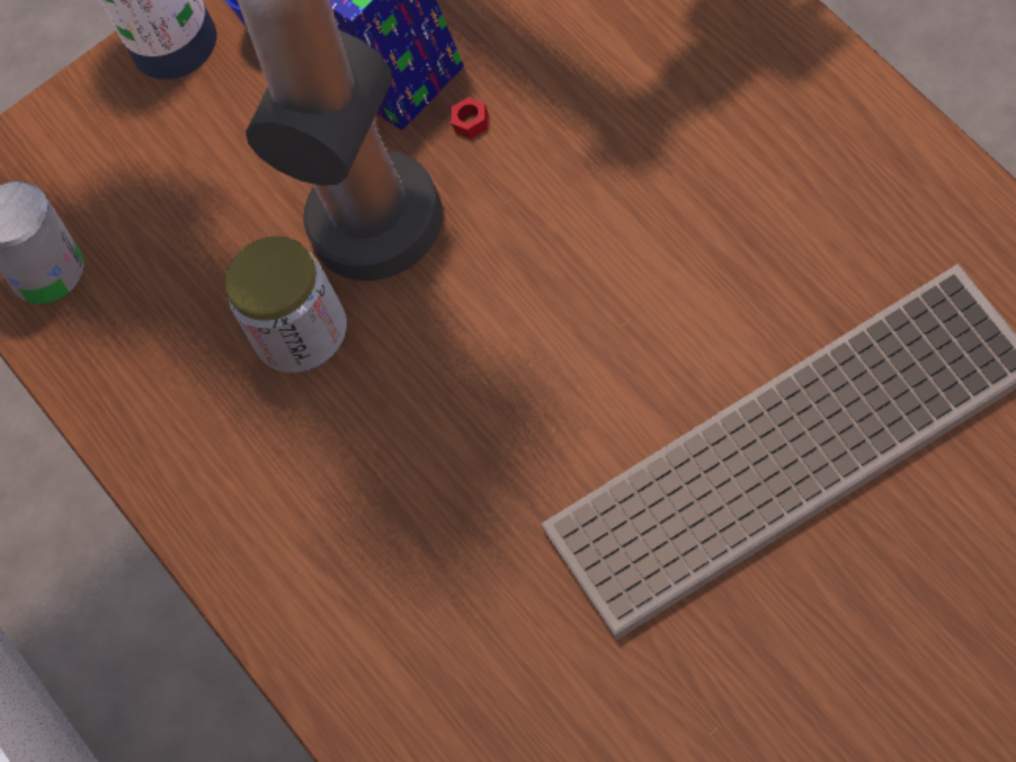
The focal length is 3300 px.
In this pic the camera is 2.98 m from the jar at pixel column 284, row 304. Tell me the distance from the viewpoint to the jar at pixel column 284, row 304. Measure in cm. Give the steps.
Depth ≈ 298.0 cm (given)
There's nothing to calculate: the depth is 298.0 cm.
